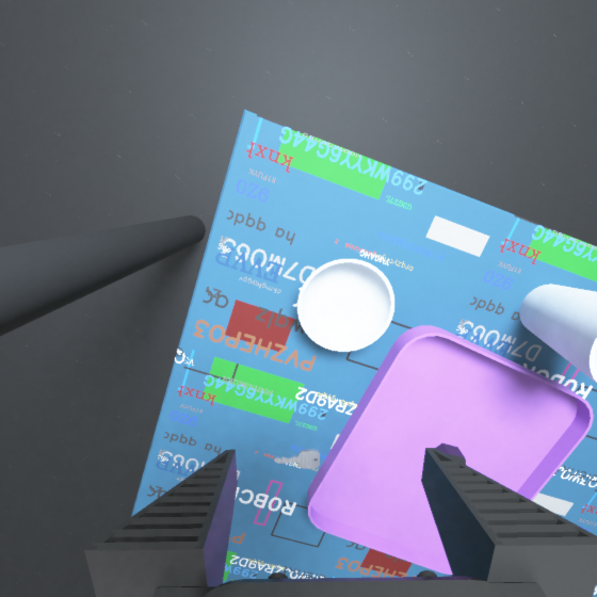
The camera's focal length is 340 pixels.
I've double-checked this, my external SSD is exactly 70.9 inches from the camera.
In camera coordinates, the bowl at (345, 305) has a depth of 12.7 inches.
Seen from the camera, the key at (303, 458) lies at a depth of 14.6 inches.
